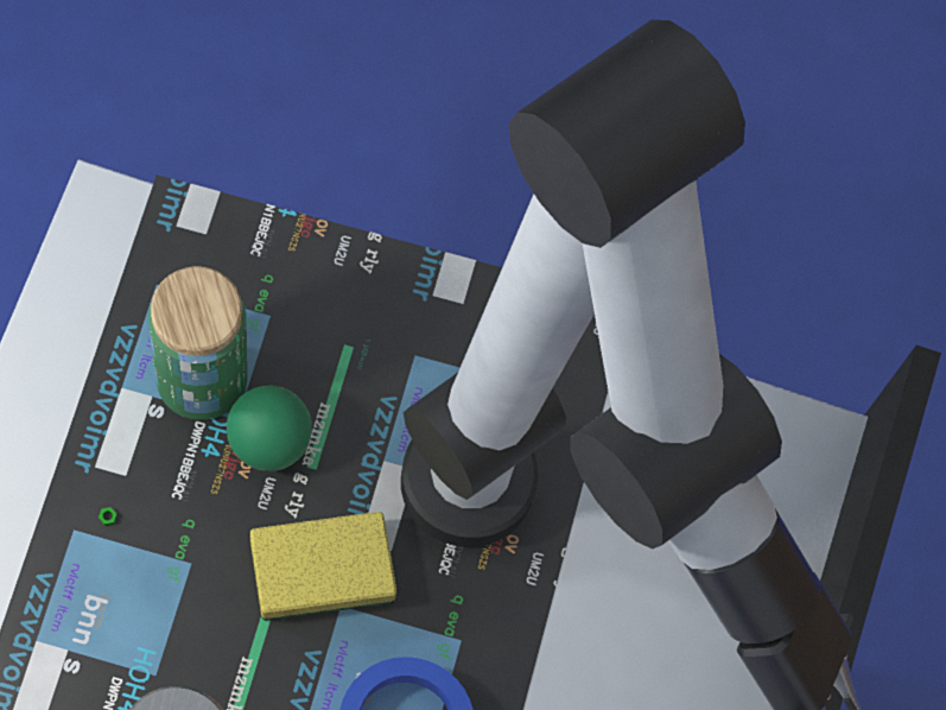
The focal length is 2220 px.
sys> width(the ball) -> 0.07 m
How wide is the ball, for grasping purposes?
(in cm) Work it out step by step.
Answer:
Real size ~ 7.0 cm (given)
So the width is 7.0 cm.
